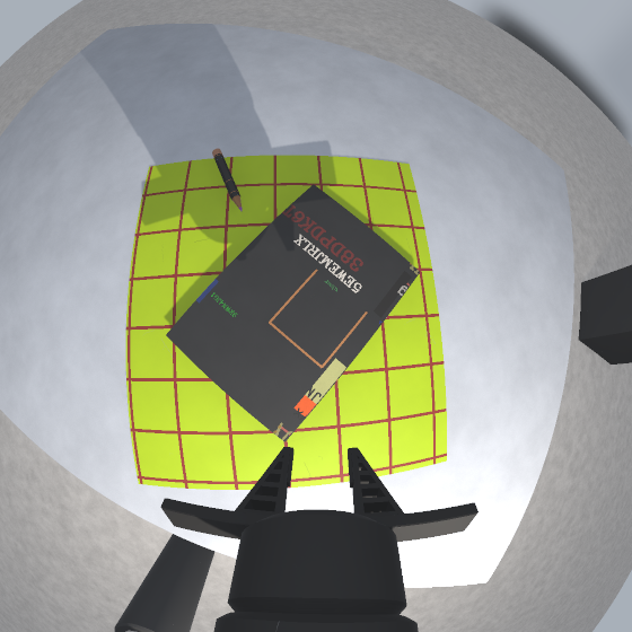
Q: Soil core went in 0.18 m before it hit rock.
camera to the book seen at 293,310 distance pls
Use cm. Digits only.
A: 23.9
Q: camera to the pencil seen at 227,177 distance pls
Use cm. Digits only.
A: 25.7
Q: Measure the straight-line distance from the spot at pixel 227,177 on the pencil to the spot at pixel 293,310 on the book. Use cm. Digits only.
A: 15
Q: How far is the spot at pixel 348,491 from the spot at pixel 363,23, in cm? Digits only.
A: 250
